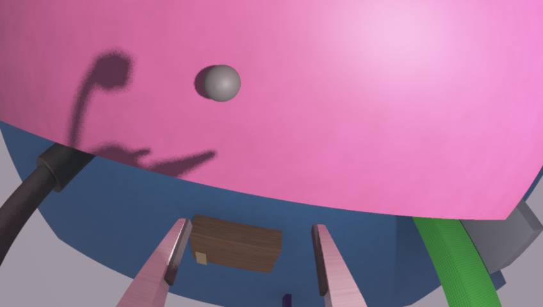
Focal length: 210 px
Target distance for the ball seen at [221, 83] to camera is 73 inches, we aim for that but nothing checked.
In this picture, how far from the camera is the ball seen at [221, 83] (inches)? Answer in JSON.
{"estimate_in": 6}
